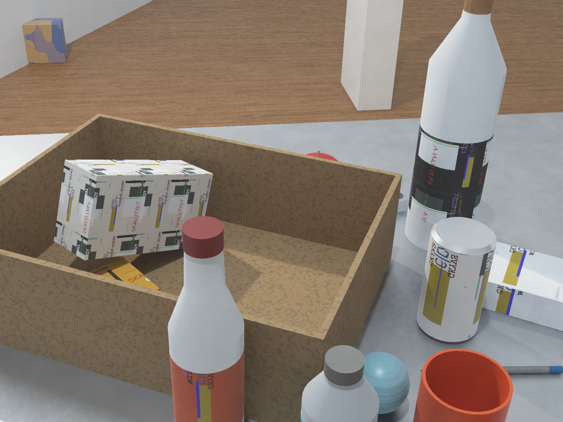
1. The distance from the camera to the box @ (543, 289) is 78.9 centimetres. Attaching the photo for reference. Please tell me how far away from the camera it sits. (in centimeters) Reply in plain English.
78.9 cm.
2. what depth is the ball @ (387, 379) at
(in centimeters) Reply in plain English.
The depth is 65.2 cm.
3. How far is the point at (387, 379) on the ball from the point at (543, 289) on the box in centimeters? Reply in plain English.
24.5 cm
